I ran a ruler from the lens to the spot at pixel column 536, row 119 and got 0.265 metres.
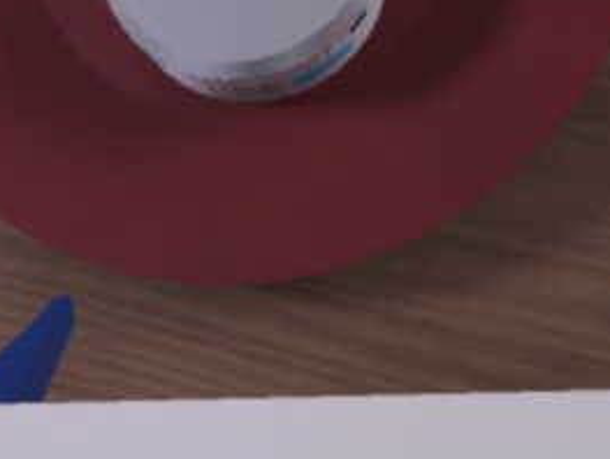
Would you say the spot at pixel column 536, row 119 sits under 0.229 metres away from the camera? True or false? False
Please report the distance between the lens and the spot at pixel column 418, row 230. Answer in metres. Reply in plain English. The camera sees the spot at pixel column 418, row 230 at a depth of 0.266 metres.
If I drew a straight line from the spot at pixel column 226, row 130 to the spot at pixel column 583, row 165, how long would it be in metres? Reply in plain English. As the crow flies, the spot at pixel column 226, row 130 to the spot at pixel column 583, row 165 is 0.139 metres.
